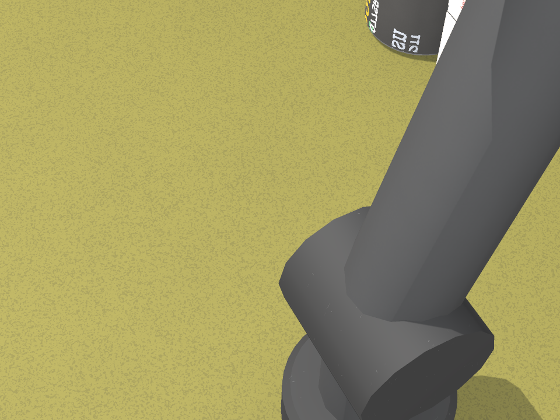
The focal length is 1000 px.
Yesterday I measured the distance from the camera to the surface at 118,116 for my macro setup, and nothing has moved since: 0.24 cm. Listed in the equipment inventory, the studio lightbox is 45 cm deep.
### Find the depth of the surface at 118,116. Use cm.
It looks closer to 63.4 cm, so I'd double-check that 0.24 cm.

